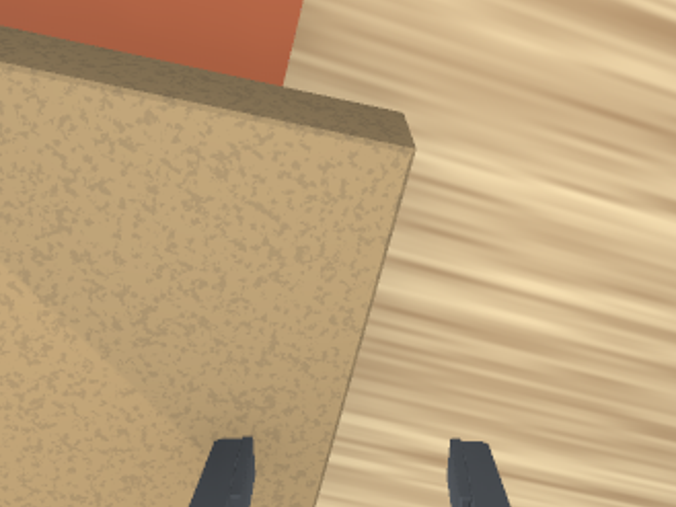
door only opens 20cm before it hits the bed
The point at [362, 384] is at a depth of 16cm.
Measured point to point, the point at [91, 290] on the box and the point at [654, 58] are 12cm apart.
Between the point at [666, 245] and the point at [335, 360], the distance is 8cm.
